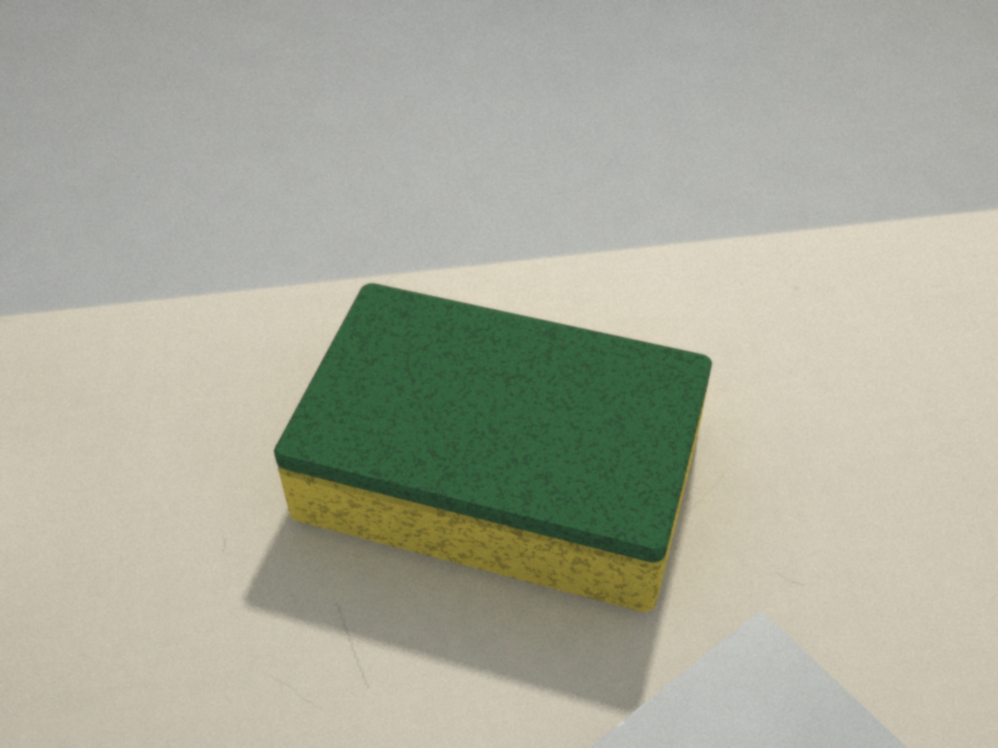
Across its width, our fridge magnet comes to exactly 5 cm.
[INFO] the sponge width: 7 cm.
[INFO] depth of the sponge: 30 cm.
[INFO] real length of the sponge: 10 cm.
